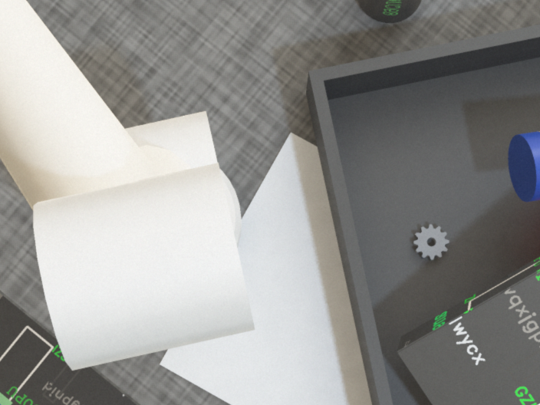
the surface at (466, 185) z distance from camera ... 1092 millimeters
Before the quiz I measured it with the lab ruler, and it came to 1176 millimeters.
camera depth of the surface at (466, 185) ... 1176 millimeters
